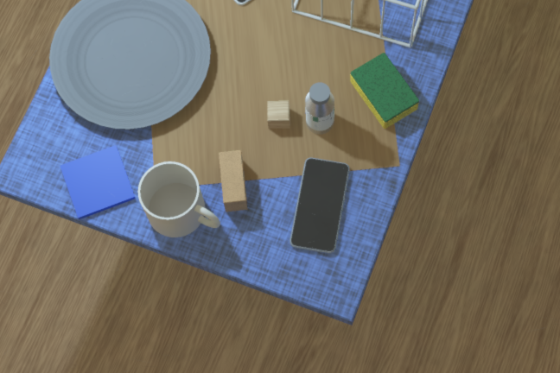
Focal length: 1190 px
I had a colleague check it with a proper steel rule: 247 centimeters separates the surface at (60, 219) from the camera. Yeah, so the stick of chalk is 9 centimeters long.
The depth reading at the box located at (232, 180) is 175 centimeters.
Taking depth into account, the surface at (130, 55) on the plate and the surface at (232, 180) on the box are 28 centimeters apart.
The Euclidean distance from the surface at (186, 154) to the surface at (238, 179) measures 11 centimeters.
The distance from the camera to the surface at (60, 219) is 247 centimeters.
